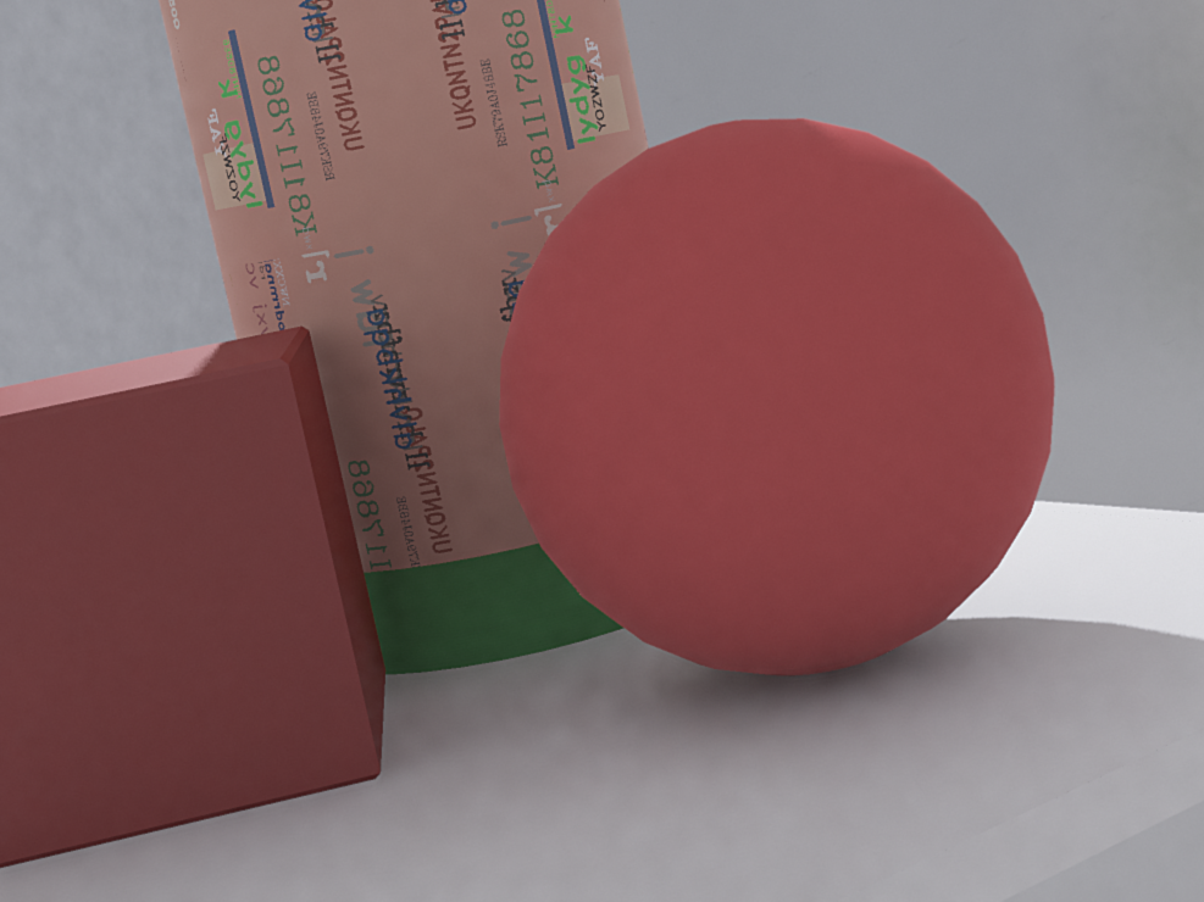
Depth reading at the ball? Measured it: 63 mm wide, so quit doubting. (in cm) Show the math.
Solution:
Real size ≈ 6.3 cm (your figure)
Edges: (500, 396), (1053, 396)
Size in the image = 1053 − 500 = 553 px
Focal length ≈ 2100 px
Depth = focal length × real size ÷ size in the image = 2100 × 6.3 ÷ 553 = 23.9 cm
